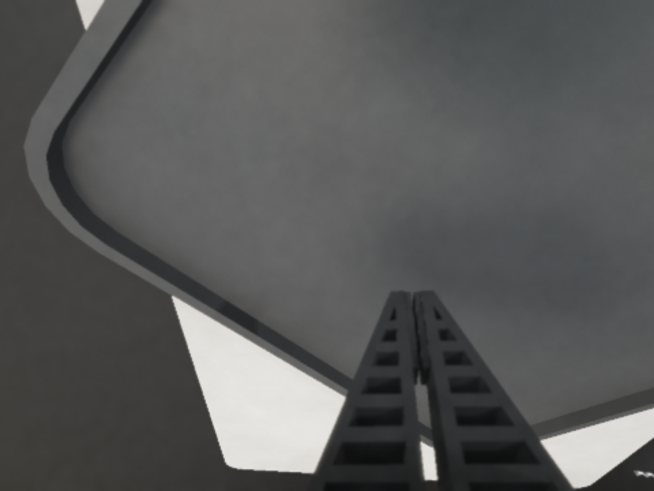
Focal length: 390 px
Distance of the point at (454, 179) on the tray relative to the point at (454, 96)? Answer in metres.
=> 0.03
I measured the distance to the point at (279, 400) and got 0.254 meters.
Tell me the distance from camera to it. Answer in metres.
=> 0.254
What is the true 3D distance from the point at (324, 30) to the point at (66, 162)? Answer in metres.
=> 0.104
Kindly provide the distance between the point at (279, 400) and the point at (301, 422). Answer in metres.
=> 0.032
